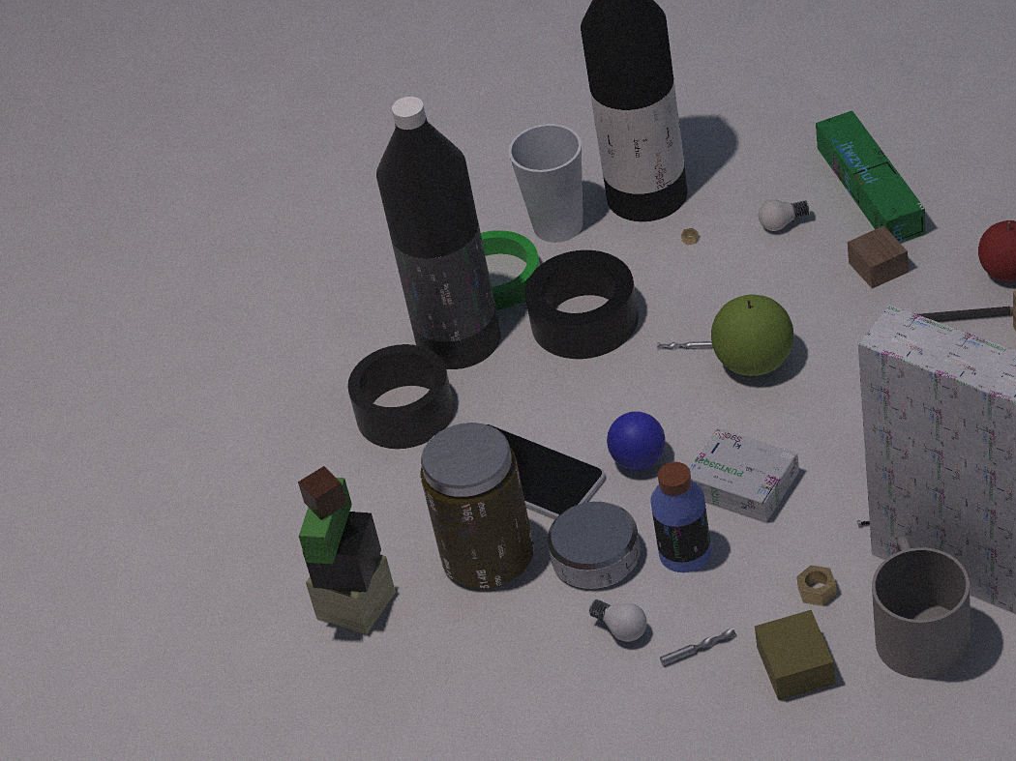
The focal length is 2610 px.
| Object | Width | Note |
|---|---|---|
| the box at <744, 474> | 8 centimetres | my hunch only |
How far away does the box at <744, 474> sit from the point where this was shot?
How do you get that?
Physical size ≈ 9.3 cm
Opposite edges: (696, 459), (787, 489)
Size in the image = √((787 - 696)² + (489 - 459)²) = 96 px
Distance from the camera = focal length · physical size / size in the image = 2610 · 9.3 / 96 = 252.8 cm
